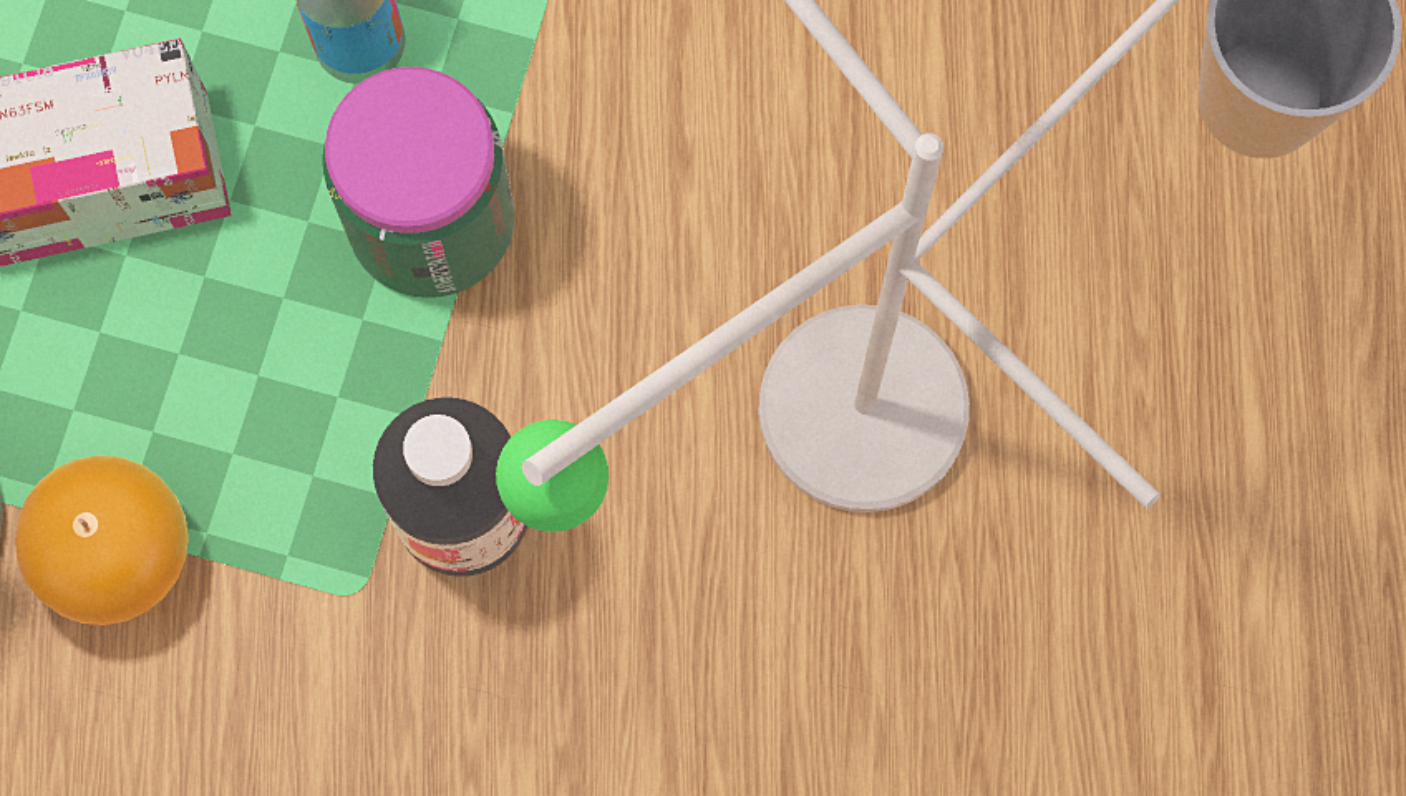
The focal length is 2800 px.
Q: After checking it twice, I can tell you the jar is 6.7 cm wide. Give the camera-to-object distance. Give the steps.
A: Physical size ~ 6.7 cm (given)
Opposite edges: (334, 203), (504, 161)
Apparent size = sqrt((504 - 334)**2 + (203 - 161)**2) = 175 px
Distance from the camera = focal length * physical size / apparent size = 2800 * 6.7 / 175 = 107.2 cm
